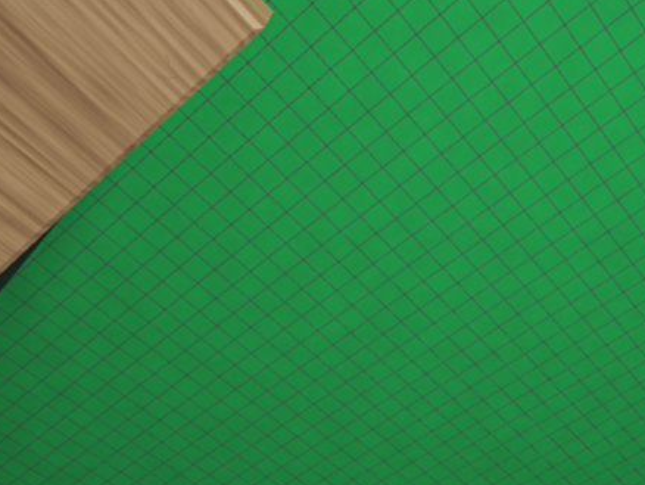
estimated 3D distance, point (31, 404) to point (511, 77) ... 1.179m
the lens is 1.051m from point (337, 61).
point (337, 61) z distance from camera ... 1.051m
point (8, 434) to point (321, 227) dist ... 0.863m
